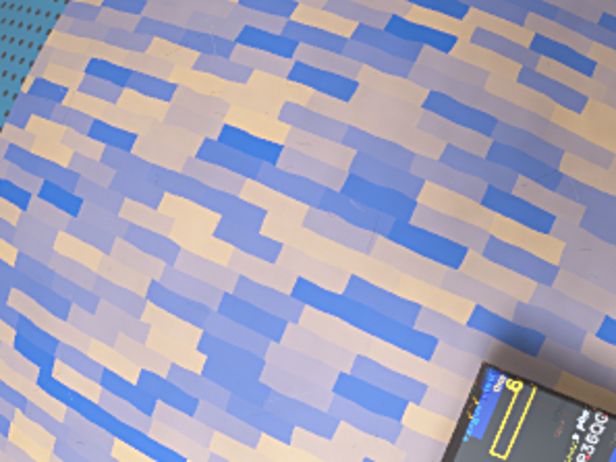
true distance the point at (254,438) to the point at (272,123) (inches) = 6.1
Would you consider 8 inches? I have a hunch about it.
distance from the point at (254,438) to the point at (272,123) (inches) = 6.1
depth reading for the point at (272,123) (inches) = 10.5
